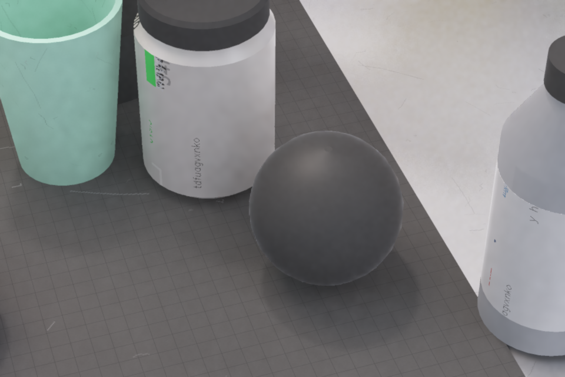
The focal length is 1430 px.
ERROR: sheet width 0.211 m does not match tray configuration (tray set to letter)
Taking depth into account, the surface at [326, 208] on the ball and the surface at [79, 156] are 0.141 m apart.
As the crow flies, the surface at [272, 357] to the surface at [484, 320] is 0.093 m.
